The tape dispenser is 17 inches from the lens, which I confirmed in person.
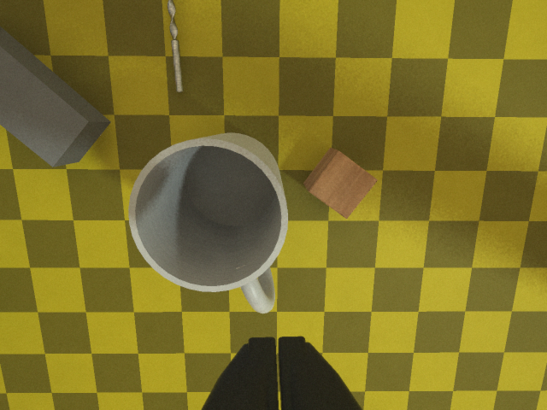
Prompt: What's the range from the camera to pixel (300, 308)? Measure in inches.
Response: It's about 10.8 inches away.

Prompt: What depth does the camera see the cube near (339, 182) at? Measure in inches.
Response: Approximately 8.6 inches.

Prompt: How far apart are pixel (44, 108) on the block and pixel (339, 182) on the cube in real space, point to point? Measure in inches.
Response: approx 7.4 inches

